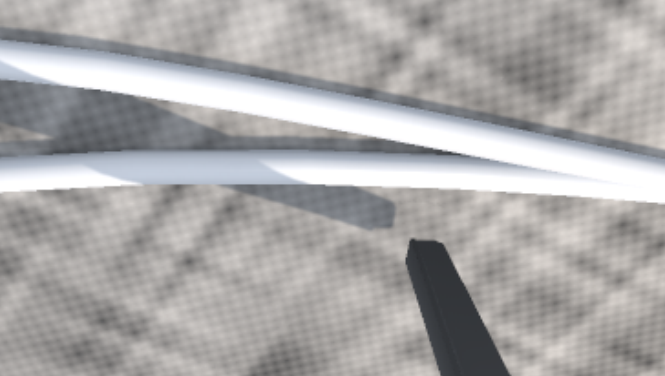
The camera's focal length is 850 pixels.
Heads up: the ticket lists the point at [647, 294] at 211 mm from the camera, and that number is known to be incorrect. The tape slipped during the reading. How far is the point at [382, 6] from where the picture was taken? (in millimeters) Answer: 109
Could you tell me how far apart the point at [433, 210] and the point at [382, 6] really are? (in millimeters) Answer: 35
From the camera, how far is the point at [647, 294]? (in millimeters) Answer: 151
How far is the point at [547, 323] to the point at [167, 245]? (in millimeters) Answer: 67
